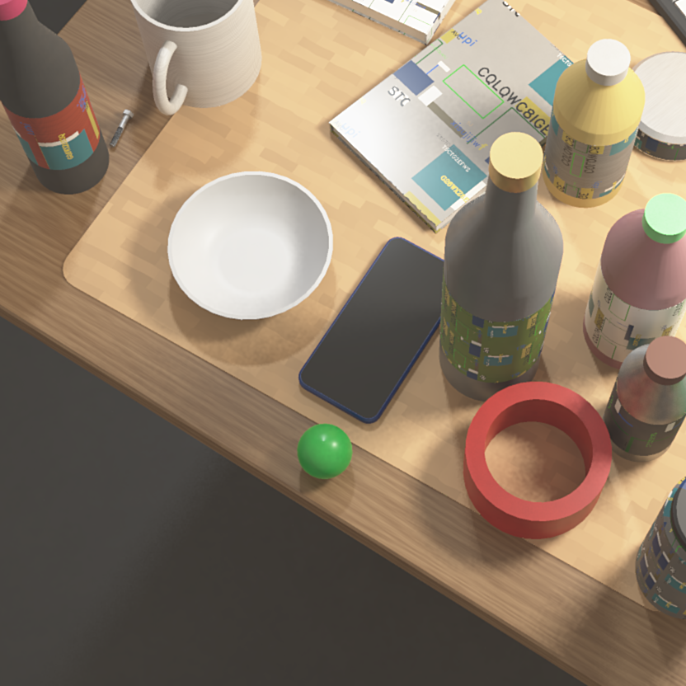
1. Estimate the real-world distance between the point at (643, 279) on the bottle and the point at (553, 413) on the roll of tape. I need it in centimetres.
13.9cm
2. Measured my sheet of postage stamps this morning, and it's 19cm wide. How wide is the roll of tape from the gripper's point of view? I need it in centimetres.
10.1cm
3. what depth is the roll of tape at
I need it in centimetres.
107.3cm
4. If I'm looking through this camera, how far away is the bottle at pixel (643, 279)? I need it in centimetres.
98.5cm
